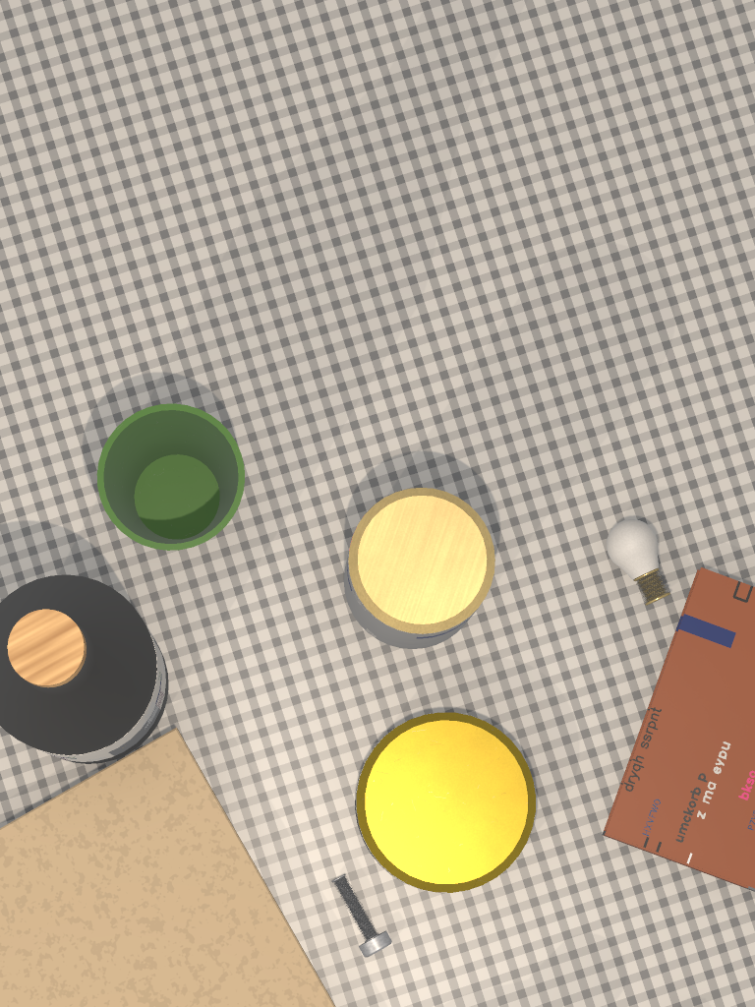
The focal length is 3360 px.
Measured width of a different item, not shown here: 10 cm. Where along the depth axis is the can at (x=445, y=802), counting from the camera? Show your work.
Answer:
Actual span ≈ 8.5 cm
Endpoints: (355, 802), (535, 802)
Span in pixels = 535 - 355 = 180 px
Distance = focal length × actual span / span in pixels = 3360 × 8.5 / 180 = 158.7 cm
